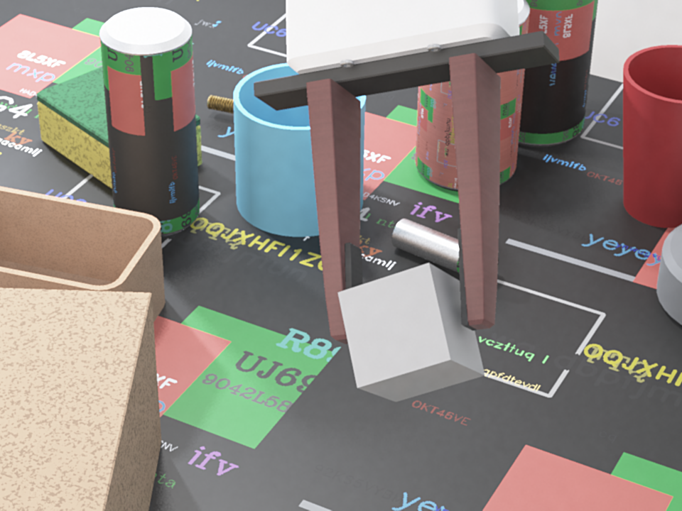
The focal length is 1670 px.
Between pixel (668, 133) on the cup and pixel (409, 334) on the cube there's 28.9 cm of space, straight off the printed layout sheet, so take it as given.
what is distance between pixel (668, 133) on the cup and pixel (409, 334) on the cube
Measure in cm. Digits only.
28.9
